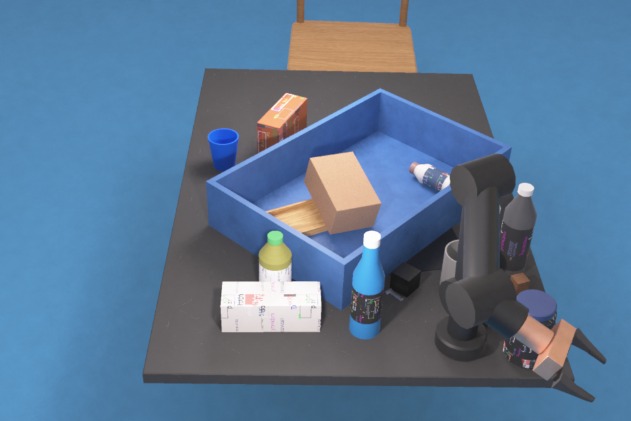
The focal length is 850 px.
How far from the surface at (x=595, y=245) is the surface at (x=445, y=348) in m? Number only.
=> 1.46
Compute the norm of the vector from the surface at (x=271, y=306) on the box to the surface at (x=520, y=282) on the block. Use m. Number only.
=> 0.52
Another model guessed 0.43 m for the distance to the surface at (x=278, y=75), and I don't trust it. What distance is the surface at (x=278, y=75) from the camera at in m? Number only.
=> 2.5
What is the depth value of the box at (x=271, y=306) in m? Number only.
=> 1.61
